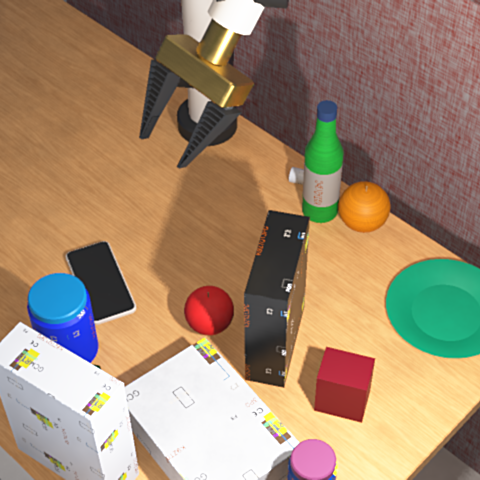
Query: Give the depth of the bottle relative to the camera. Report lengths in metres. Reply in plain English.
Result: The depth of the bottle is 1.67 m.
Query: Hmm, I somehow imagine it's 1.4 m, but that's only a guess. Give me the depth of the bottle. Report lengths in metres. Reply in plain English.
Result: The bottle has a depth from the camera of 1.67 m.
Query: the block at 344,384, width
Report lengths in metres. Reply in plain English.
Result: The true width of the block at 344,384 is 0.07 m.
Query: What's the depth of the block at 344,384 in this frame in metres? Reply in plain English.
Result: Seen from the camera, the block at 344,384 lies at a depth of 1.47 m.
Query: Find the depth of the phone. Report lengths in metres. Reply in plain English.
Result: Measured from the camera, the phone is 1.69 m away.
